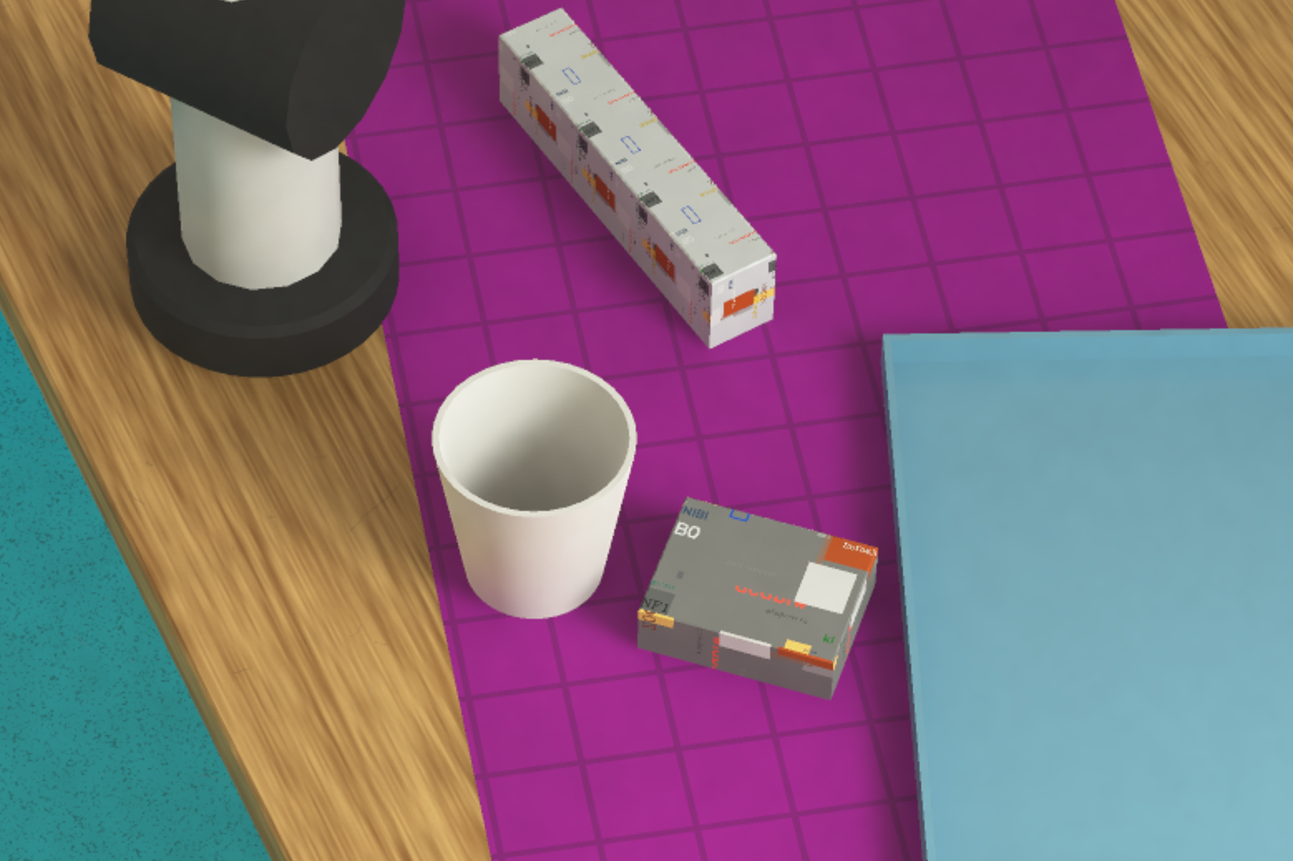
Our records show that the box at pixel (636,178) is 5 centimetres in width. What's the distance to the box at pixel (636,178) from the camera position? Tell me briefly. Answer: Depth: 215 centimetres.
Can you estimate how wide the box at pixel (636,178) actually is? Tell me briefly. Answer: 5 centimetres wide.
